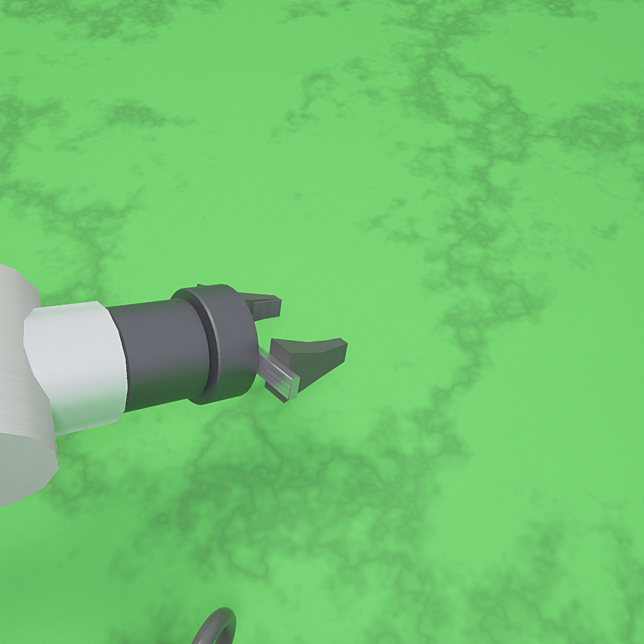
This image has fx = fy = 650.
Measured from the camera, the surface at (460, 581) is 0.432 m away.
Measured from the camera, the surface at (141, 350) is 0.323 m away.
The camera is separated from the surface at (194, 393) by 0.355 m.
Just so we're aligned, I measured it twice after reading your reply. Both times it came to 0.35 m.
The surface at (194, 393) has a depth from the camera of 0.35 m.
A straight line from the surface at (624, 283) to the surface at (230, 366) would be 0.386 m long.
